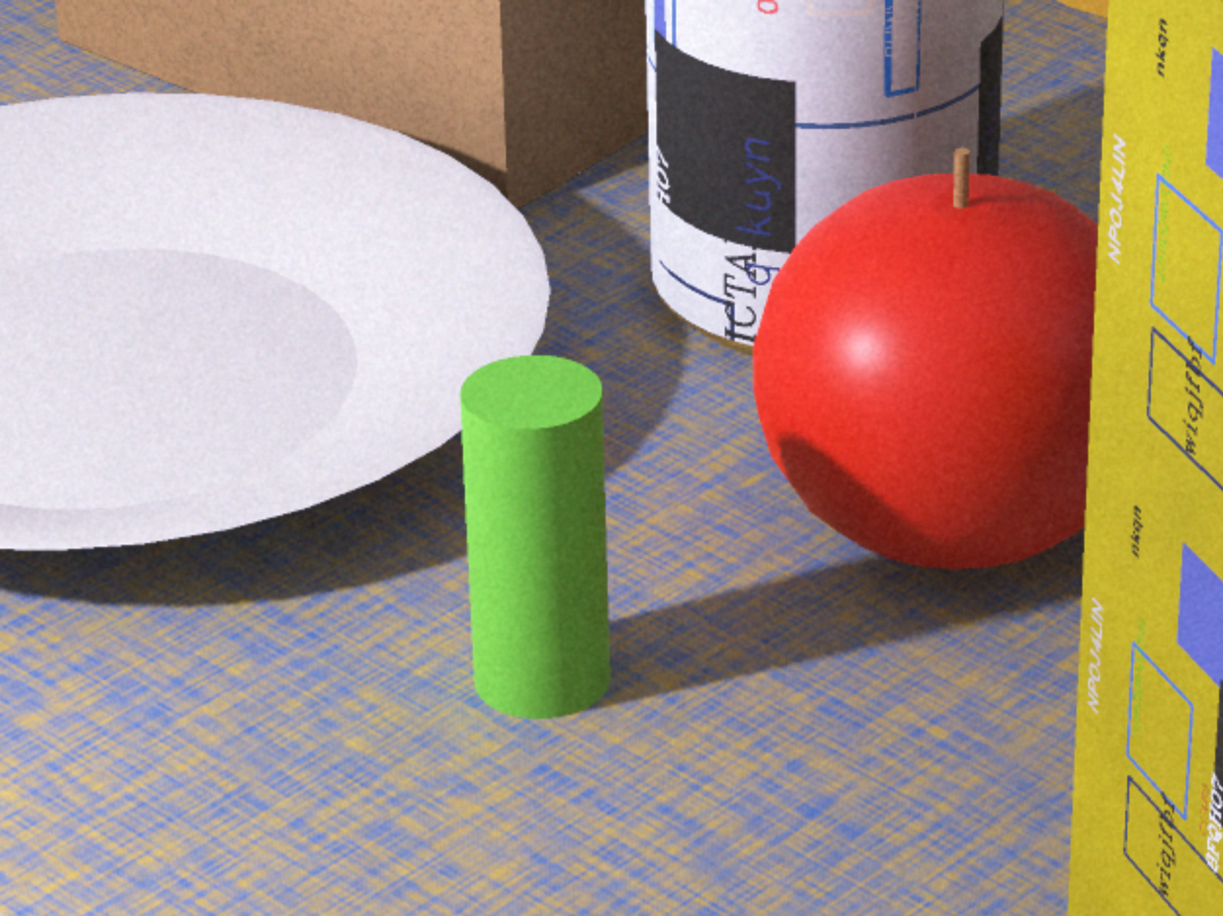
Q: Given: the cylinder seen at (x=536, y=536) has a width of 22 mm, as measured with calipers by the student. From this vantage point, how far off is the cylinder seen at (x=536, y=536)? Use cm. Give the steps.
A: True span ≈ 2.2 cm (from the question)
Opposite edges: (466, 539), (605, 535)
Apparent span = √((605 - 466)² + (539 - 535)²) = 139 px
Focal length ≈ 4360 px
Depth = focal length × true span / apparent span = 4360 × 2.2 / 139 = 69.0 cm
